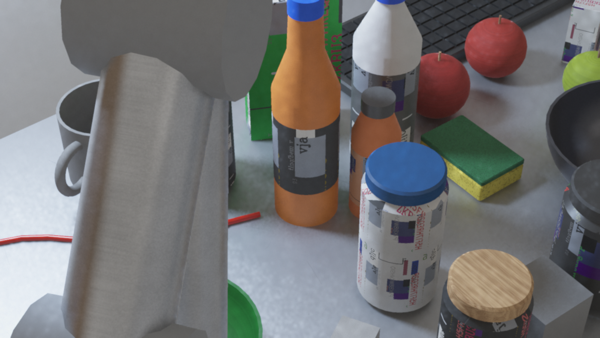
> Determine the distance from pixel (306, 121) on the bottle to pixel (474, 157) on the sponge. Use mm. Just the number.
202
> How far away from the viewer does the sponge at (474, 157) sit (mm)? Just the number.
959
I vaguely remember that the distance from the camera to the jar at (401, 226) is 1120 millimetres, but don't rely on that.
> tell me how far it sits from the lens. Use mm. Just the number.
772
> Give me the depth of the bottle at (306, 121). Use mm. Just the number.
843
